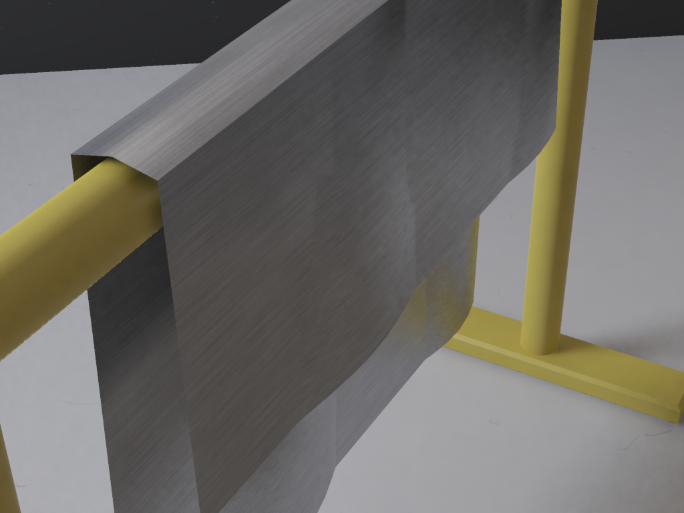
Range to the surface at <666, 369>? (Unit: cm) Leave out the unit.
63.1
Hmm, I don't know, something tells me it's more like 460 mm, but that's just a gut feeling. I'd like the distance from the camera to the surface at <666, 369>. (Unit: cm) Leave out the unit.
63.1
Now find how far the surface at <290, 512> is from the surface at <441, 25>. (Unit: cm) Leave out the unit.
18.4
